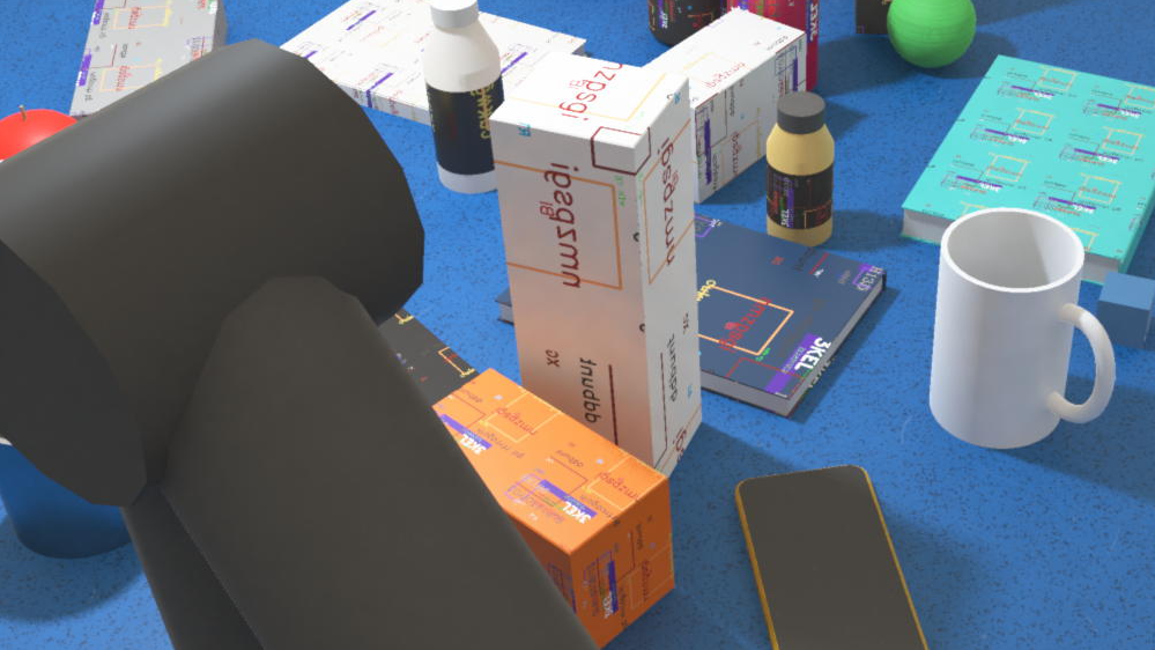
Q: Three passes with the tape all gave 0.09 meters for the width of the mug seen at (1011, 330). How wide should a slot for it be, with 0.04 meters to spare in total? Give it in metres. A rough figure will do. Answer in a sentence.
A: That comes to 0.13 meters.
